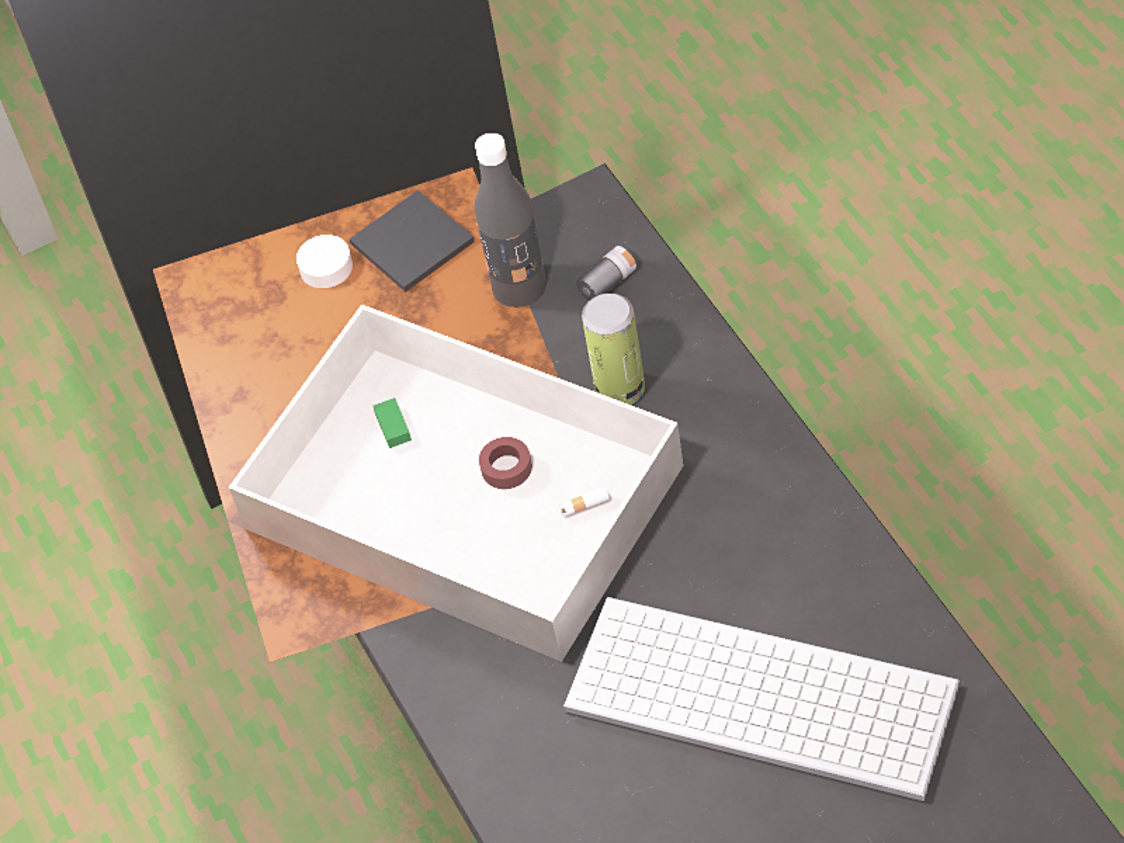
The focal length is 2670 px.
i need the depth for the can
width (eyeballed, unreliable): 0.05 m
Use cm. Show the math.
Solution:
Real span ≈ 5.2 cm
Edge pixels: (589, 353), (638, 345)
Span in pixels = sqrt((638 - 589)^2 + (353 - 345)^2) = 50 px
Distance = focal length * real span / span in pixels = 2670 * 5.2 / 50 = 277.7 cm
